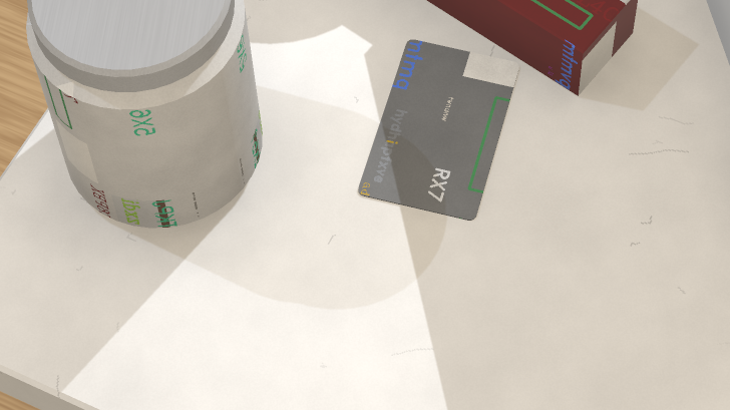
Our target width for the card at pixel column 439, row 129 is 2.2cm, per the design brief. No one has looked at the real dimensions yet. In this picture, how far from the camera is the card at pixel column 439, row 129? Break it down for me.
Real span ~ 5.4 cm
Edges: (383, 112), (497, 145)
Apparent span = sqrt((497 - 383)**2 + (145 - 112)**2) = 119 px
Focal length ~ 1920 px
Depth = focal length * real span / apparent span = 1920 * 5.4 / 119 = 87.1 cm
